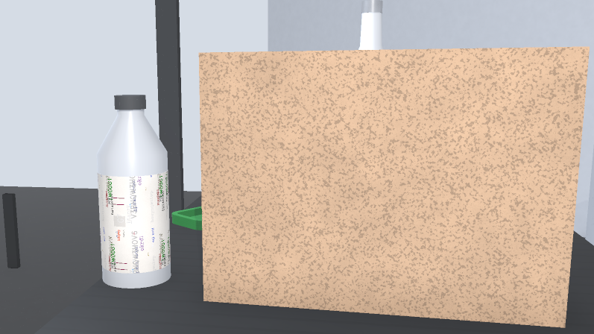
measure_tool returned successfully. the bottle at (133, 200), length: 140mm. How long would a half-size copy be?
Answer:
70mm.
